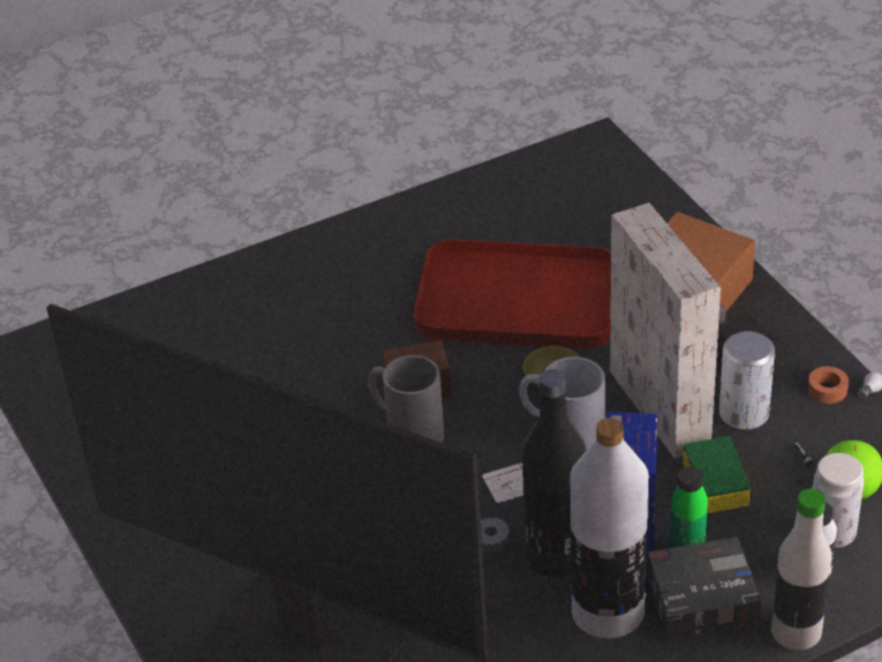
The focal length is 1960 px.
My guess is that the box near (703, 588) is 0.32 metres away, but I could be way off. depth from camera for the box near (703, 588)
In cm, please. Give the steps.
Physical span: about 12.0 cm
Edges: (654, 596), (751, 579)
Span in pixels = sqrt((751 - 654)^2 + (596 - 579)^2) = 98 px
Distance from the camera = focal length * physical span / span in pixels = 1960 * 12.0 / 98 = 240.0 cm
